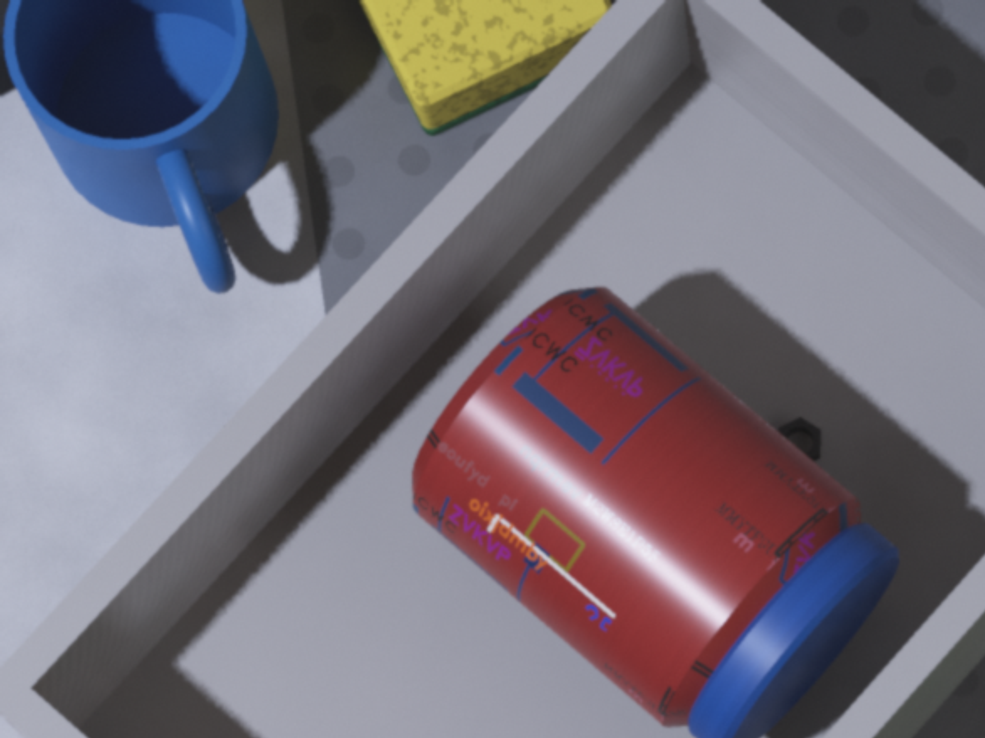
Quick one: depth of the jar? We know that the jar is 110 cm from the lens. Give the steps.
Distance = 110.0 cm (given)
So the depth is 110.0 cm.
